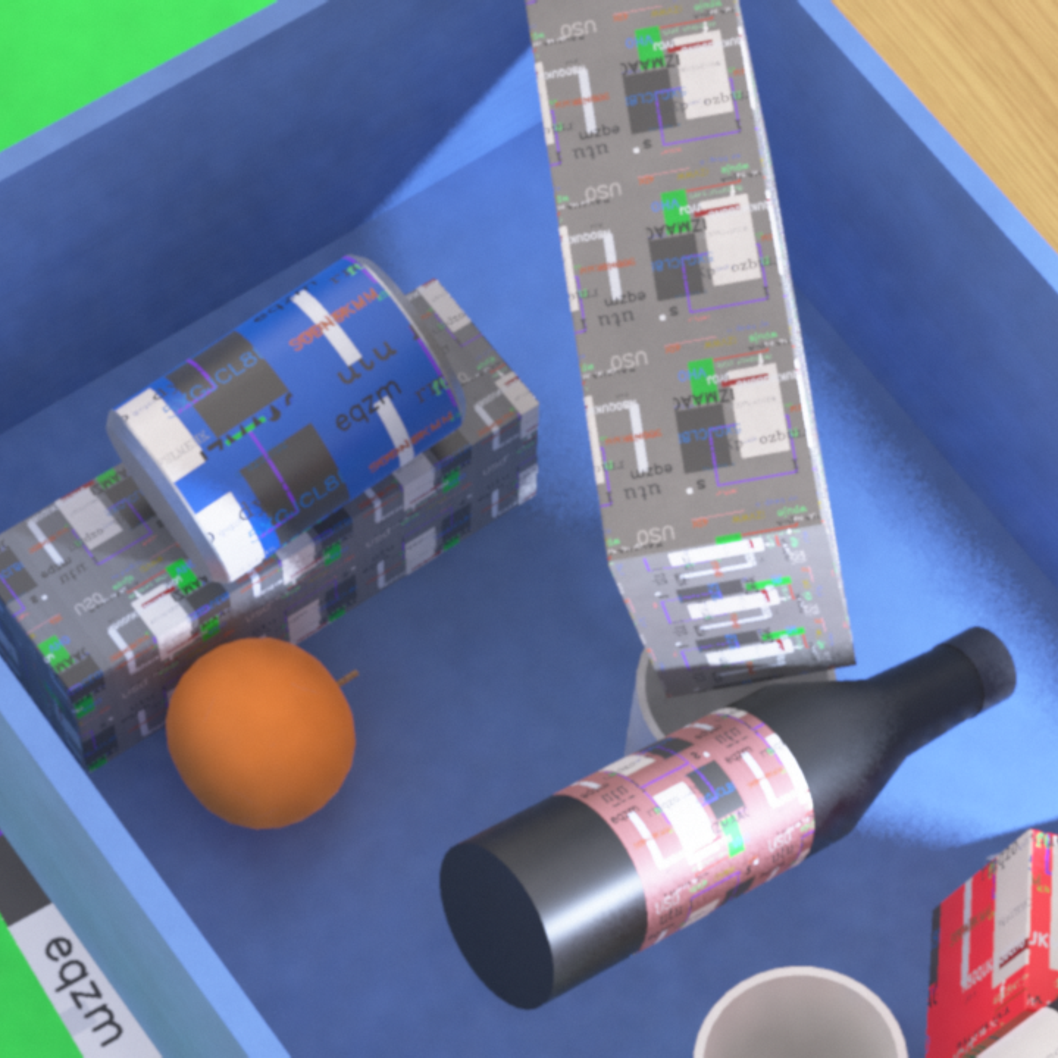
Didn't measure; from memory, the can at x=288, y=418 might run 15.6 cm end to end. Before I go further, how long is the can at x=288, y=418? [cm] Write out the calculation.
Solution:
Depth ≈ 118.7 cm
Opposite edges: (153, 507), (425, 326)
Span in pixels = √((425 − 153)² + (507 − 326)²) = 327 px
Focal length ≈ 3390 px
Actual span = depth × span in pixels / focal length = 118.7 × 327 / 3390 = 11.4 cm
